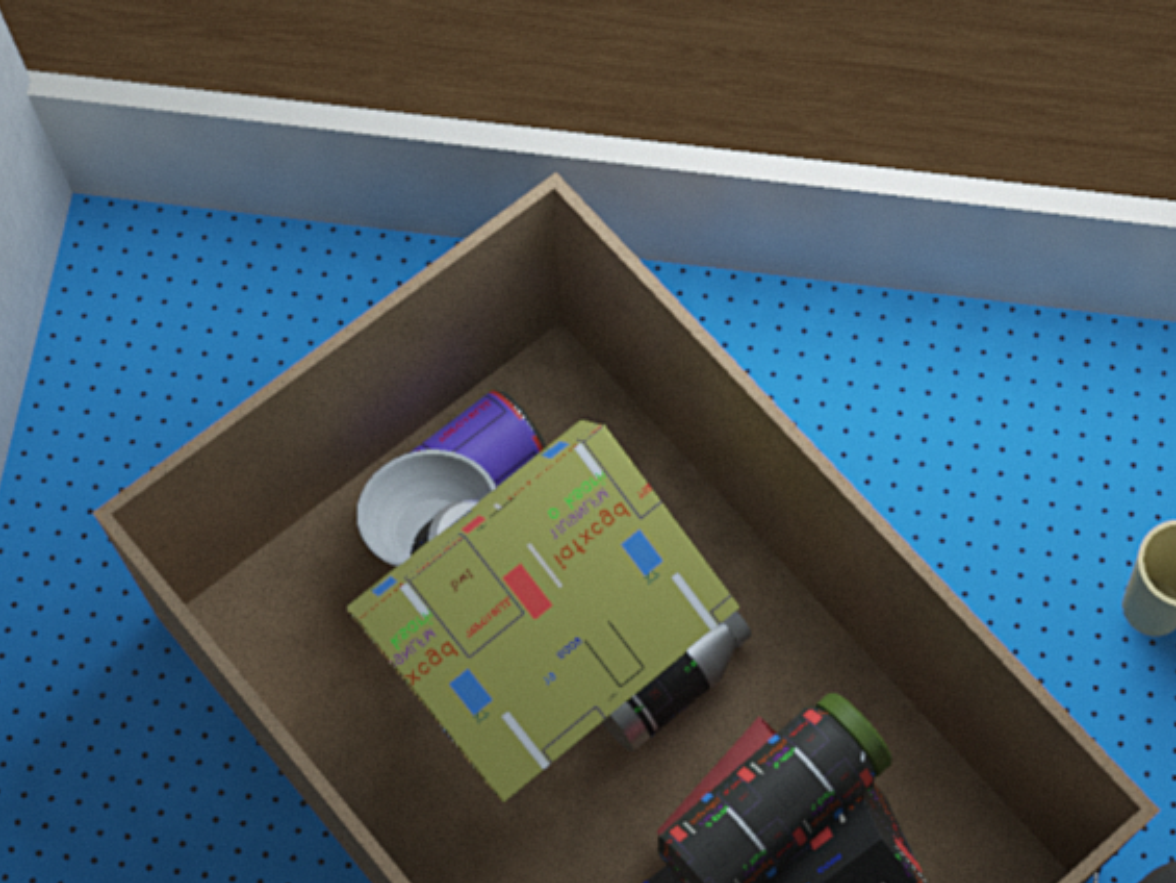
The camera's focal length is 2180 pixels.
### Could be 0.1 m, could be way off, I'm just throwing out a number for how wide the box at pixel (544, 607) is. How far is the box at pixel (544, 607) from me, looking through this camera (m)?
1.44

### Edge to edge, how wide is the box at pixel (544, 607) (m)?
0.21

